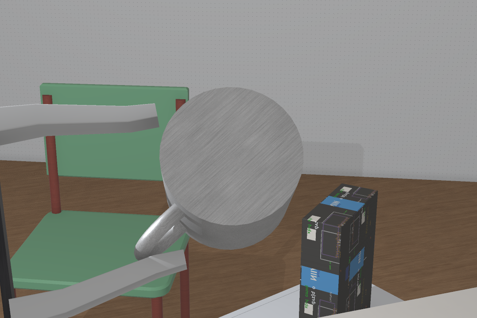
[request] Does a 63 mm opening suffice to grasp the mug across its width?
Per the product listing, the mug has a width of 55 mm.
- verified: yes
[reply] yes
